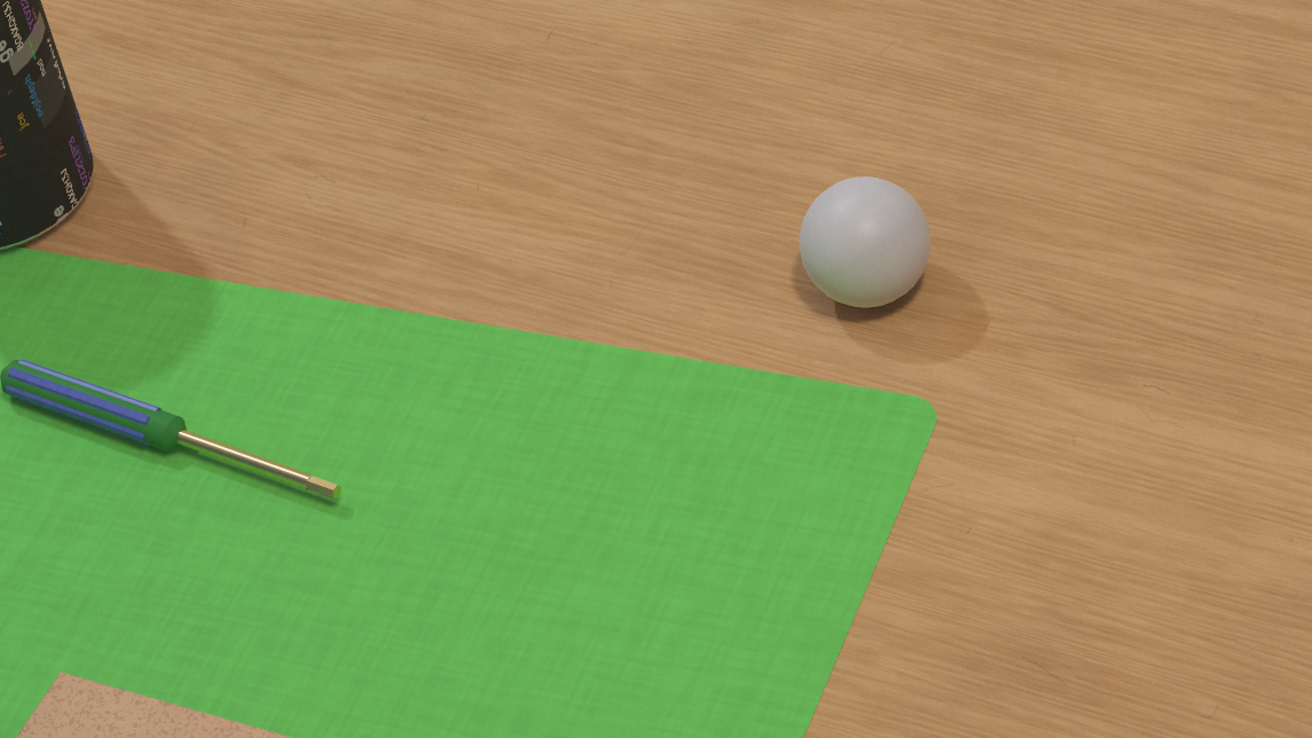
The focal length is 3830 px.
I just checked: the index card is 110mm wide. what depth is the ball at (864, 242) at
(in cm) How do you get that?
Physical span ≈ 3.9 cm
Edges: (800, 242), (929, 242)
Span in the image = 929 − 800 = 129 px
Distance from the camera = focal length × physical span ÷ span in the image = 3830 × 3.9 ÷ 129 = 115.8 cm
